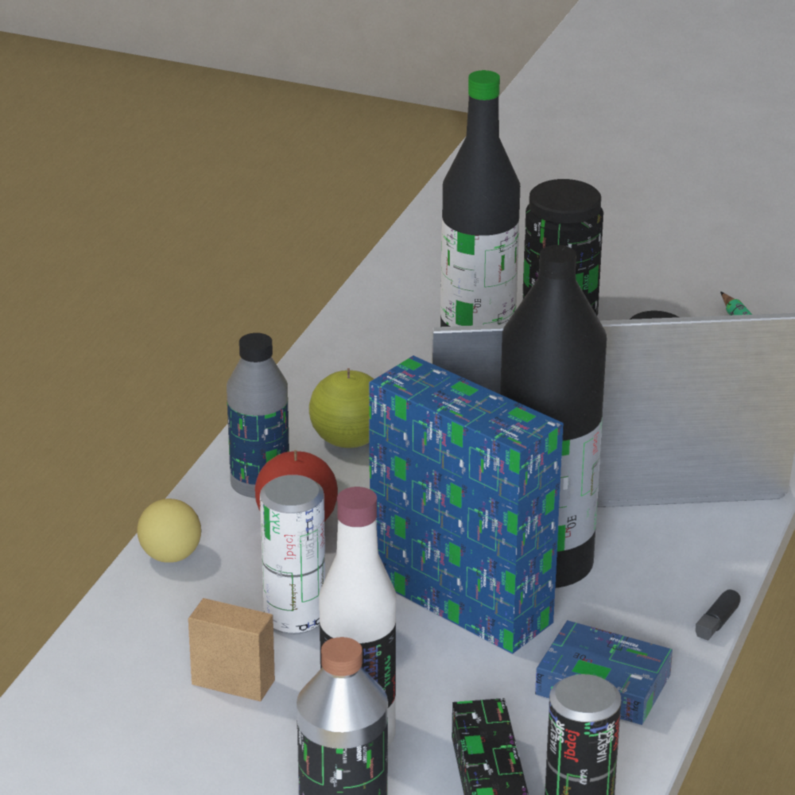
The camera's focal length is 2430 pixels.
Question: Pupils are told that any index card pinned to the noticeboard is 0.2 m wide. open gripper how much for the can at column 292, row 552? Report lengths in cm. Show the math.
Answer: Distance ≈ 203.8 cm
Edges: (261, 555), (324, 554)
Size in pixels = √((324 - 261)² + (555 - 554)²) = 63 px
Physical size = distance × size in pixels / focal length = 203.8 × 63 / 2430 = 5.3 cm
